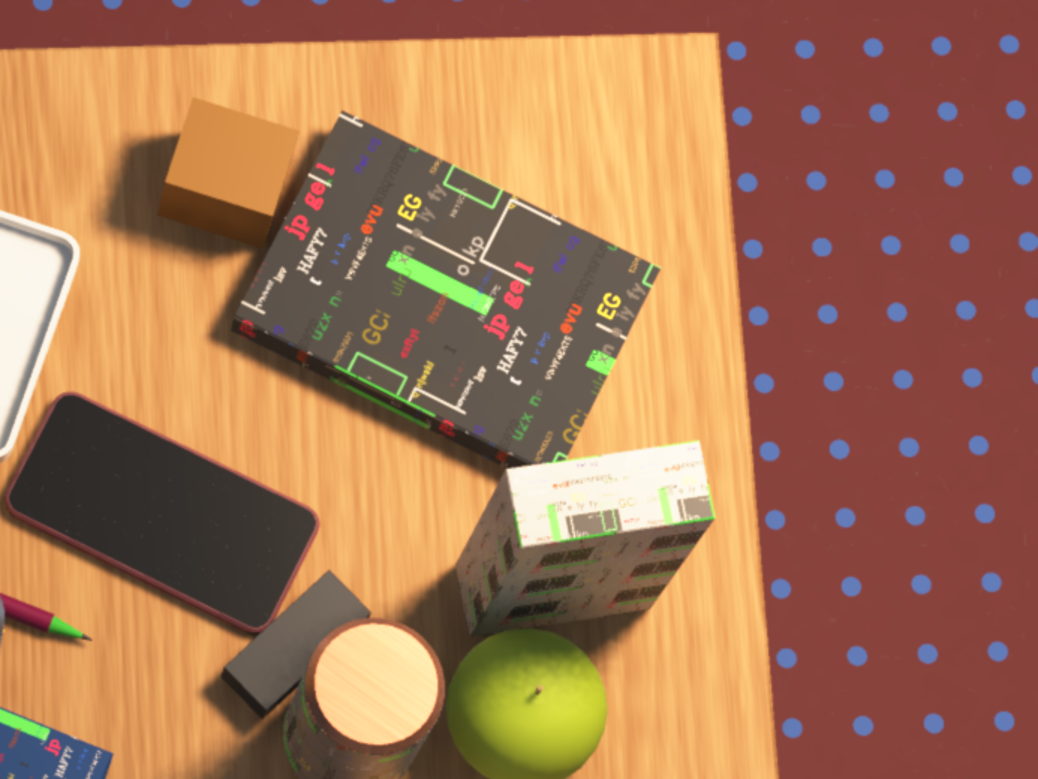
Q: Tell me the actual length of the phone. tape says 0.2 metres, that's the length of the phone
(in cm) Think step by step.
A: Physical span = 20.0 cm (given)
No estimate is needed, so the answer is 20.0 cm.
